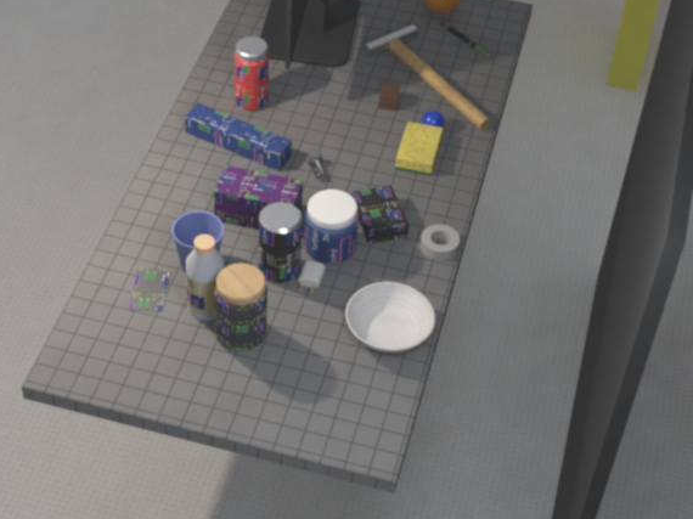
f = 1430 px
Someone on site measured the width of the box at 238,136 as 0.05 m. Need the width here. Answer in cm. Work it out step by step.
Actual span = 5.0 cm (from the question)
Answer: 5.0 cm
